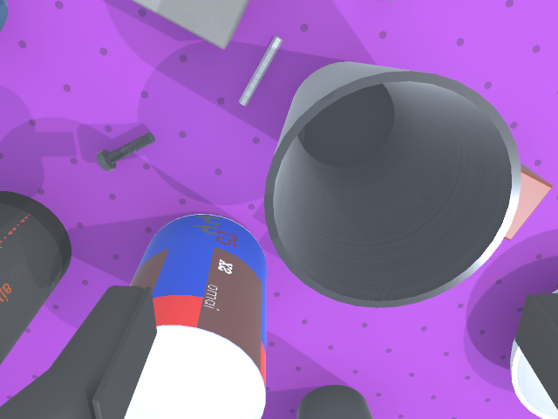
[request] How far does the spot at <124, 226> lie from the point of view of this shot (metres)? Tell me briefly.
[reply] About 0.287 m from the camera.
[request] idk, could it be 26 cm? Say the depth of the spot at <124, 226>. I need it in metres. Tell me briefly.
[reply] Roughly 0.287 m.
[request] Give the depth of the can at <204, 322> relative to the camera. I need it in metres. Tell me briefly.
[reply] Depth: 0.193 m.
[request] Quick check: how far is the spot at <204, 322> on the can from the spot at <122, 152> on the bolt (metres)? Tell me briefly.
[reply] About 0.114 m apart.
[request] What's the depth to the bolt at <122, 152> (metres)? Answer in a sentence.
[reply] The bolt at <122, 152> sits about 0.259 m away.
